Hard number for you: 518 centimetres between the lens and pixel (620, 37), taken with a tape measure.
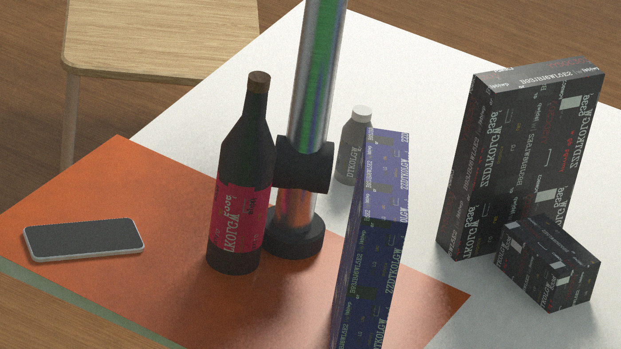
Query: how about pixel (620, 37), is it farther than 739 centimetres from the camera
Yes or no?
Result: no
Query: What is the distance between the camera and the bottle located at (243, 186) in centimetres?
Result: roughly 232 centimetres
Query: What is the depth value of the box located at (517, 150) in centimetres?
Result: roughly 243 centimetres
